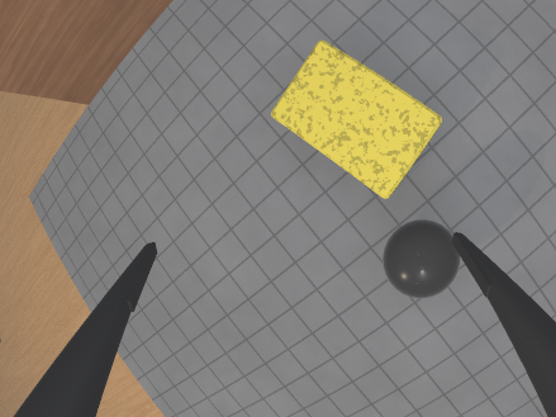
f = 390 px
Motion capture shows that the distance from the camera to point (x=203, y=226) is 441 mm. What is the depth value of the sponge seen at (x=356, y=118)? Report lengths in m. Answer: 0.324
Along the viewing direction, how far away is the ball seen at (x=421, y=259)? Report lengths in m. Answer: 0.296
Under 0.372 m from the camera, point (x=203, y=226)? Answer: nope
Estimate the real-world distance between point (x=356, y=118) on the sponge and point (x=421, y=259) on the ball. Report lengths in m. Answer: 0.129
